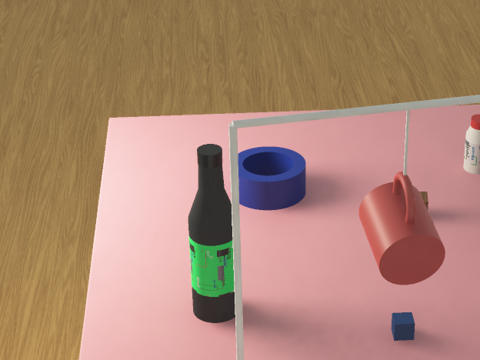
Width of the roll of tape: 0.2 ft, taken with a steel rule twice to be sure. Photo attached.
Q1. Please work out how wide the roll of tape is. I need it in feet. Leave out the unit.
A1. 0.2

